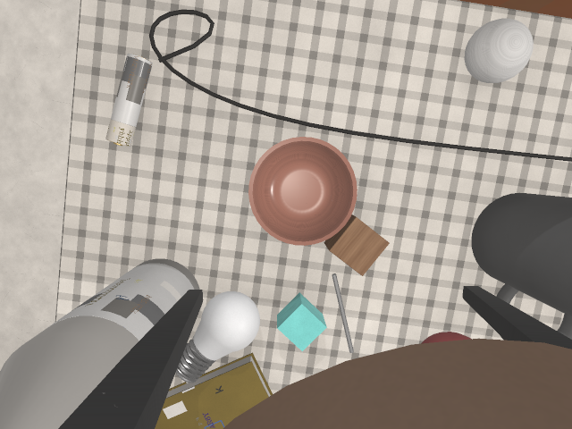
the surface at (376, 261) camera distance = 31 centimetres.
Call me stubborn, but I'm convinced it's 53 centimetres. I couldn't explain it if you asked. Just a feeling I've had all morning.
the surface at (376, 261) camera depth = 31 centimetres.
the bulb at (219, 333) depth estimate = 27 centimetres.
